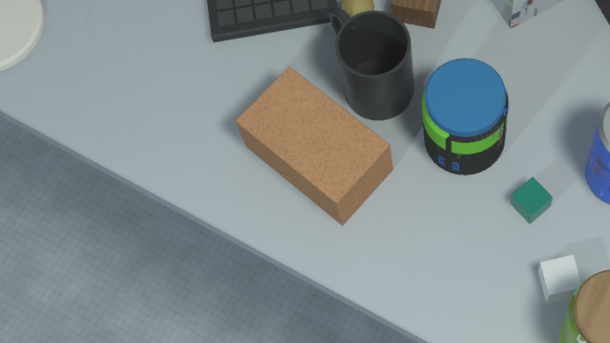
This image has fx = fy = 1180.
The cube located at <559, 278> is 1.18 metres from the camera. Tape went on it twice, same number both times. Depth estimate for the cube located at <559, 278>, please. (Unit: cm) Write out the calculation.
Distance from the camera ≈ 118.0 cm (given)
So the depth is 118.0 cm.
